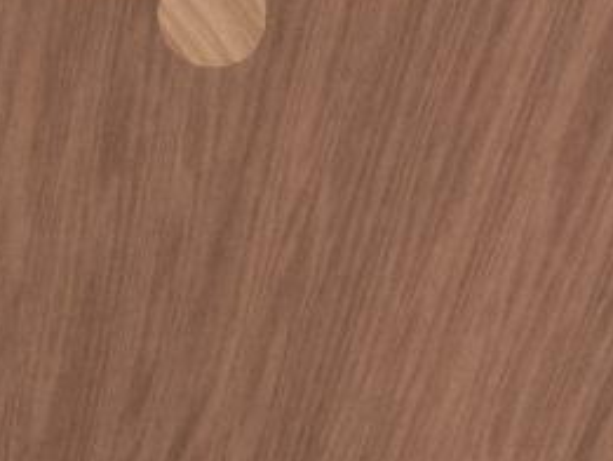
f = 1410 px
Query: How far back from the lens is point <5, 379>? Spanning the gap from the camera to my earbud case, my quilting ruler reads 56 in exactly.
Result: 17.1 in
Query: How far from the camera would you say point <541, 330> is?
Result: 17 in
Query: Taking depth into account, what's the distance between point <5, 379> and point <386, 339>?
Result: 4.6 in
